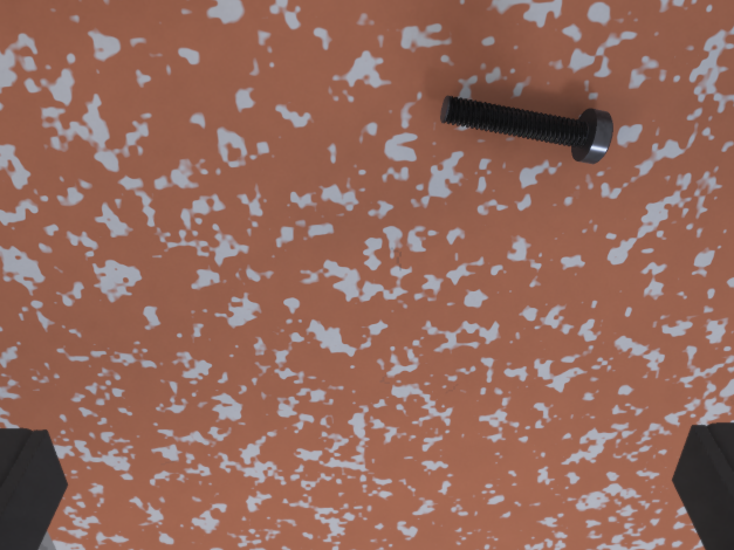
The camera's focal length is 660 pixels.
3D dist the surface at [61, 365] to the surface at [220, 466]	2.2 inches
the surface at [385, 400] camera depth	7.6 inches
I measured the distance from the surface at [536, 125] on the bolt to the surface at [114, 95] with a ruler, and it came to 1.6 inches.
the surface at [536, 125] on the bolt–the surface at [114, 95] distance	1.6 inches
